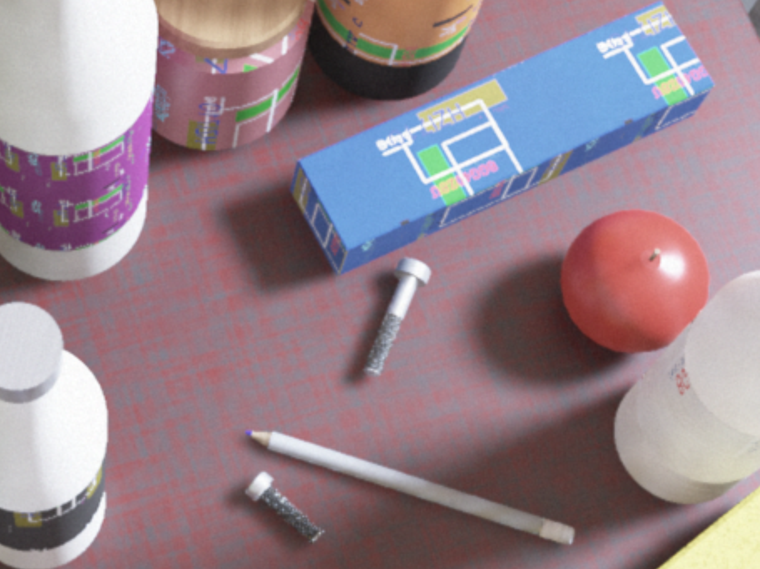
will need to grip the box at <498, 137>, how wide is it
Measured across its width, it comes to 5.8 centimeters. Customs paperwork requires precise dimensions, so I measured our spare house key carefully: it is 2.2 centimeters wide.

5.8 centimeters

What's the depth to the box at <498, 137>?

Roughly 98.5 centimeters

